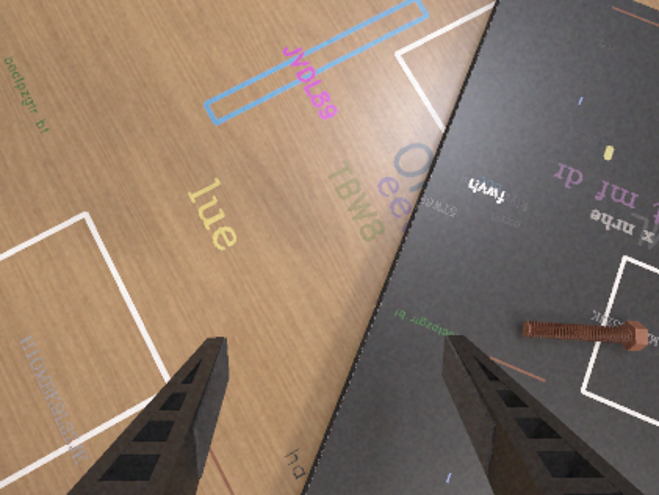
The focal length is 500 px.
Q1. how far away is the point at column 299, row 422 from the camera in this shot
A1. roughly 194 millimetres

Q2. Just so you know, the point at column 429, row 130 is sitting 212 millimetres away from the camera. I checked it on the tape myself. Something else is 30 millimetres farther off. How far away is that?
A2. 242 millimetres

